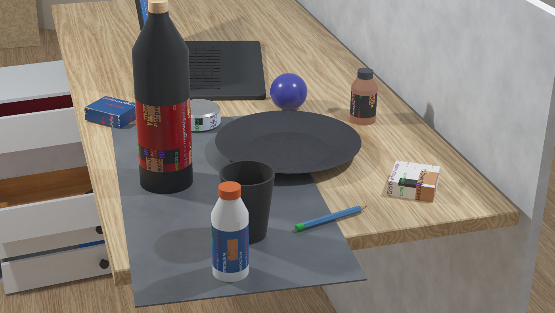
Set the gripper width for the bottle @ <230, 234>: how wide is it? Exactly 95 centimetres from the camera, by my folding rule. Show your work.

Distance = 95.0 cm (from the question)
Endpoints: (211, 231), (248, 231)
Size in pixels = 248 - 211 = 37 px
Focal length ~ 900 px
True size = distance * size in pixels / focal length = 95.0 * 37 / 900 = 3.9 cm
